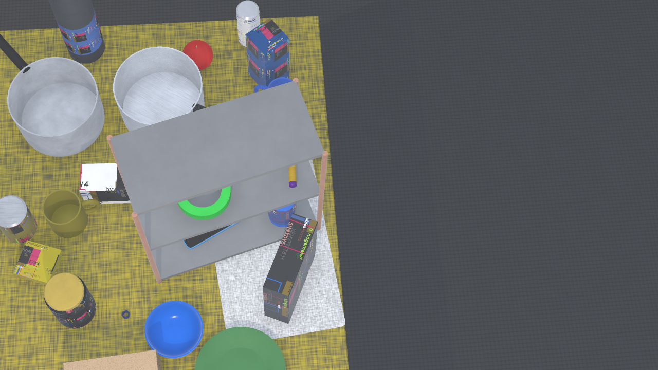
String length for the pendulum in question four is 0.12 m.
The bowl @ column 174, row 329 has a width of 0.12 m.
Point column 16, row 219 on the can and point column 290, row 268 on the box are 0.61 m apart.
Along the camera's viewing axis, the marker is 2.15 m out.
